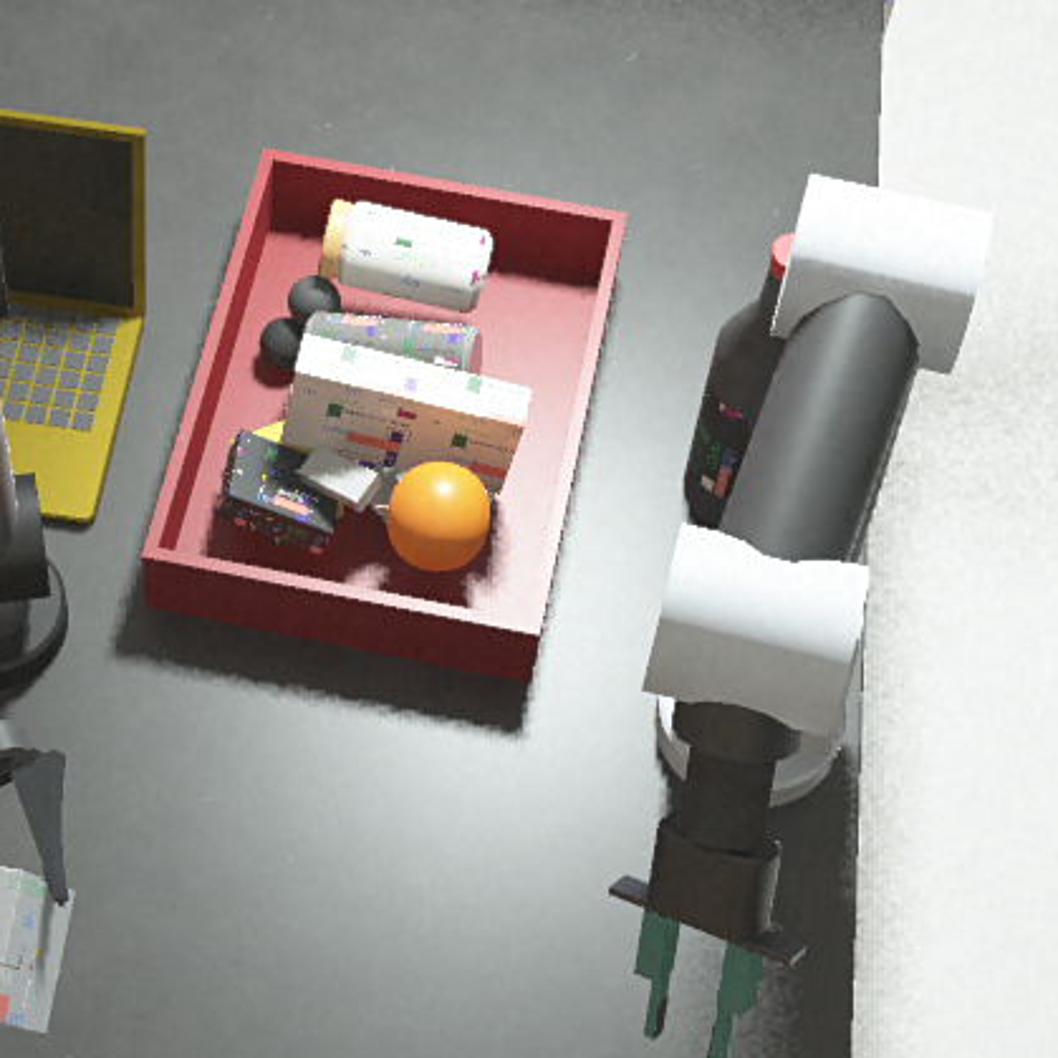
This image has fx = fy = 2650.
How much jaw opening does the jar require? 0.06m
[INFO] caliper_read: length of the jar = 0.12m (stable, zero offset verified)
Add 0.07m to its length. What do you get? 0.19m
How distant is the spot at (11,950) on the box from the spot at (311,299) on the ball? 0.7m
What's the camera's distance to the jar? 1.94m
